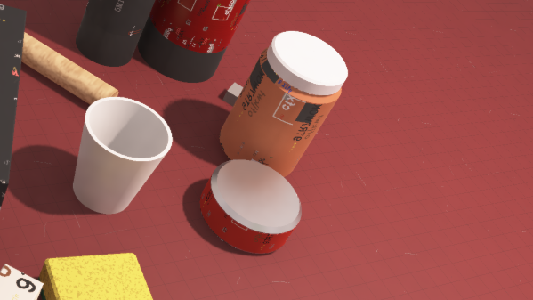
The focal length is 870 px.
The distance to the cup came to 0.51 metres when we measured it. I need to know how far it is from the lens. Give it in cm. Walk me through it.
Depth ≈ 51.0 cm (your figure)
No estimate is needed, so the answer is 51.0 cm.
